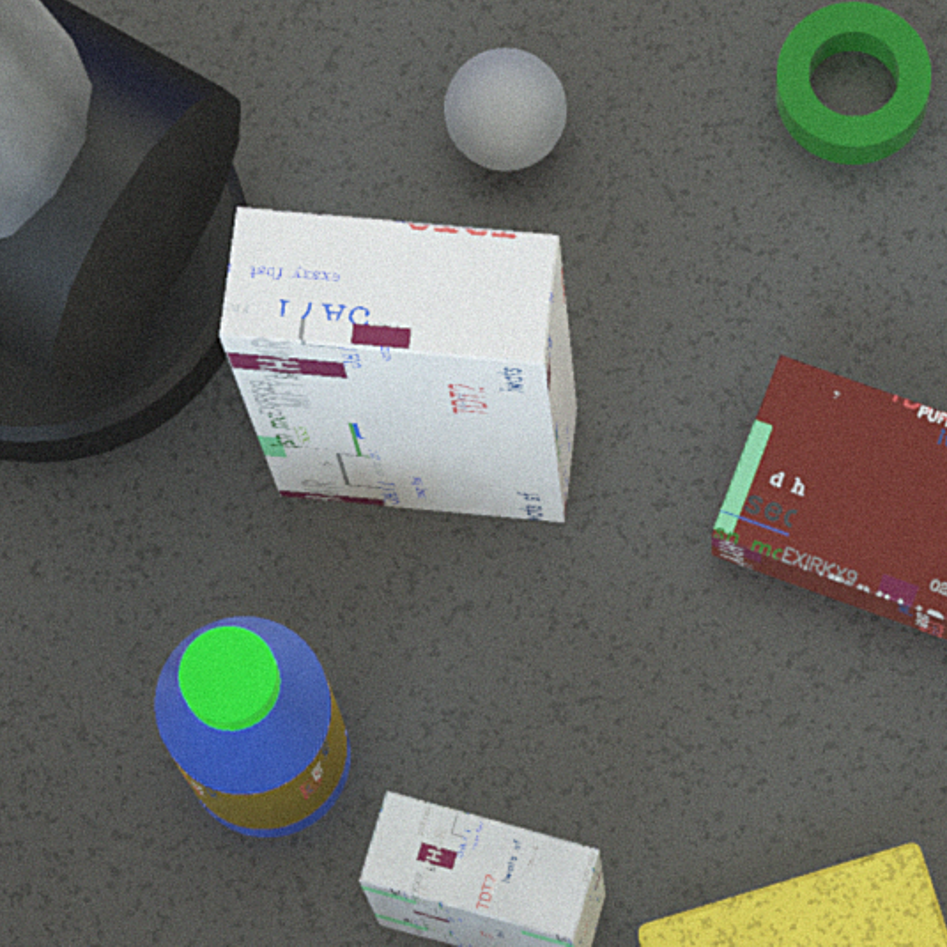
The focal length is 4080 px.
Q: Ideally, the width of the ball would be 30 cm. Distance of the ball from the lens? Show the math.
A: Physical size ~ 4.2 cm
Opposite edges: (451, 82), (559, 136)
Size in the image = sqrt((559 - 451)**2 + (136 - 82)**2) = 121 px
Distance from the camera = focal length * physical size / size in the image = 4080 * 4.2 / 121 = 141.6 cm
